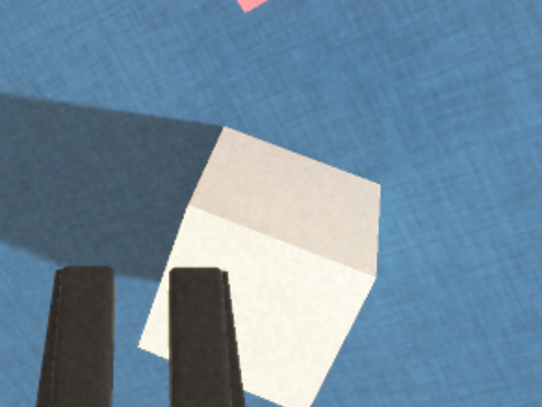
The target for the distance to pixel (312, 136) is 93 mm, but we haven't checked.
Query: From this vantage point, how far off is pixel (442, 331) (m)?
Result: about 0.192 metres
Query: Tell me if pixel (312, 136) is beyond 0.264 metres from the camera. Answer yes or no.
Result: no
